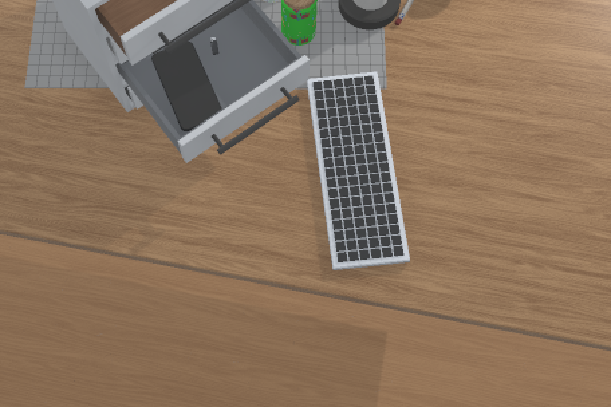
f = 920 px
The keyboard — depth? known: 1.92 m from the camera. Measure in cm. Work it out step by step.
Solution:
Distance ≈ 192.0 cm (from the question)
Answer: 192.0 cm
